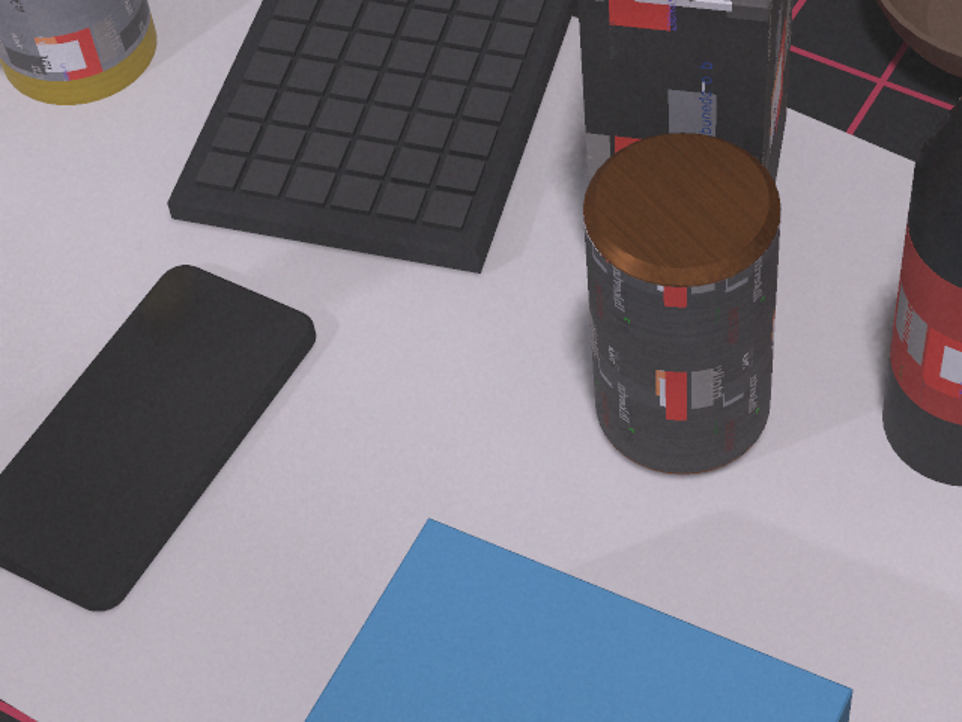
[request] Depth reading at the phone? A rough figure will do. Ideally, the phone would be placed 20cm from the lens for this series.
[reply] 80cm.
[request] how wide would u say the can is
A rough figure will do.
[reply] 6cm.
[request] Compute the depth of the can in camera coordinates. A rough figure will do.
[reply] 70cm.
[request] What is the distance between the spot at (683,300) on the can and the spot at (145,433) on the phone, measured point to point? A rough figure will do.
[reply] 23cm.
